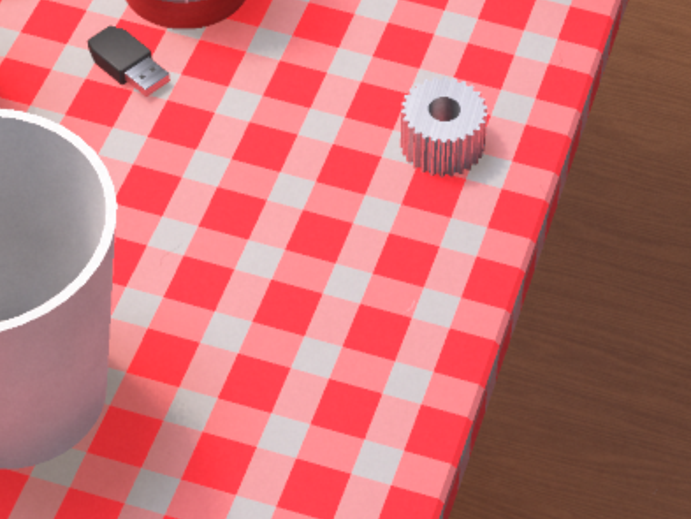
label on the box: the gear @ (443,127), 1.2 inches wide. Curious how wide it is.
1.2 inches
